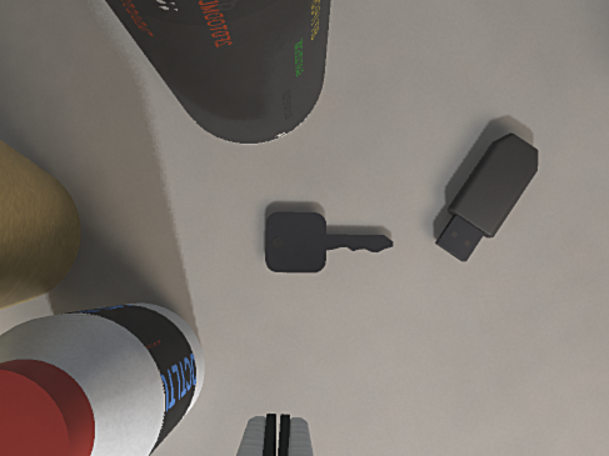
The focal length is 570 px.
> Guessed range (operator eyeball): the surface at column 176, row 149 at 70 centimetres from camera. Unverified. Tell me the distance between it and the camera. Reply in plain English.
Relative to the camera, the surface at column 176, row 149 sits at a depth of 20.6 centimetres.
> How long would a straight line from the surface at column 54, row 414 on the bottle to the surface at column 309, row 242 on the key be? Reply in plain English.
The distance from the surface at column 54, row 414 on the bottle to the surface at column 309, row 242 on the key is 11 centimetres.
